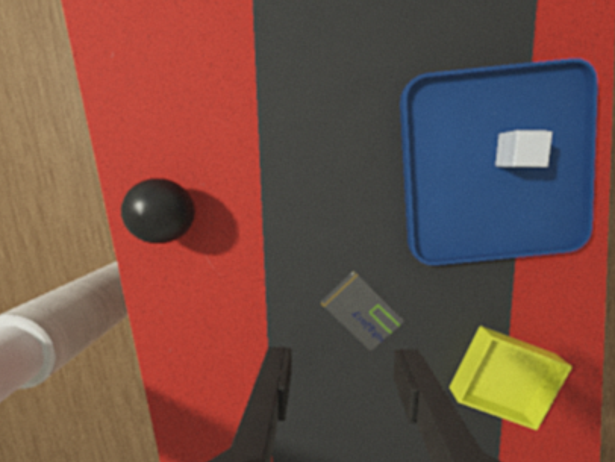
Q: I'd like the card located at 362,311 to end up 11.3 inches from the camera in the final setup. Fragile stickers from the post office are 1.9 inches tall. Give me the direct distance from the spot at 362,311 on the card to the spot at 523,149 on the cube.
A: Approx. 9.3 inches.
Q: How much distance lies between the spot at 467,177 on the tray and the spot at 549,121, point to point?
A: Approx. 4 inches.
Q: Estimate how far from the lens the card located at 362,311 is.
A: Approx. 14.7 inches.
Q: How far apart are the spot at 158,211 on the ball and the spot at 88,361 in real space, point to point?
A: Approx. 52.5 inches.
